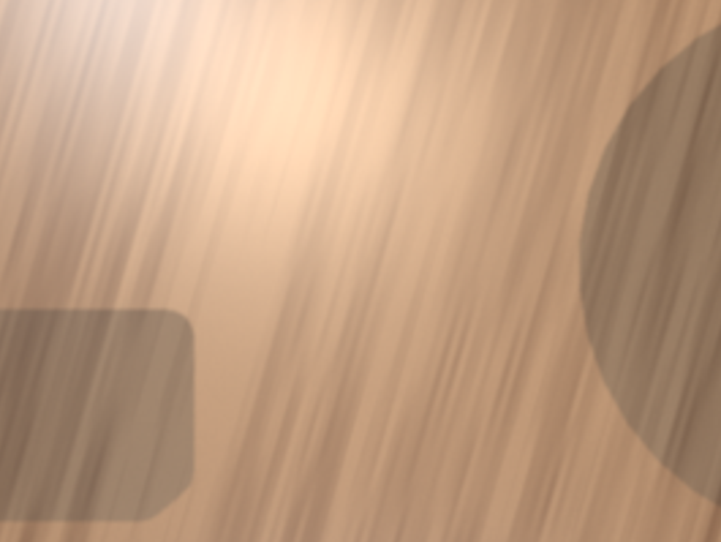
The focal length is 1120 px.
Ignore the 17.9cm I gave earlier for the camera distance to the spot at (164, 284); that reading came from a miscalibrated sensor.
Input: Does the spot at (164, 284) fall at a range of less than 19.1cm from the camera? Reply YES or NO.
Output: YES
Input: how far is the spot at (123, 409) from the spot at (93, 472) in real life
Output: 1cm
